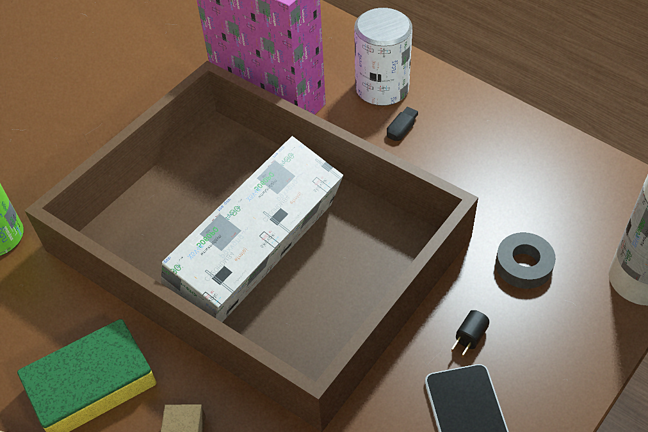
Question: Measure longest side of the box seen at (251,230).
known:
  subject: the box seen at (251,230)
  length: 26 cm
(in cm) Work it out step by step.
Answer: True size ≈ 26.0 cm (from the question)
No estimate is needed, so the answer is 26.0 cm.
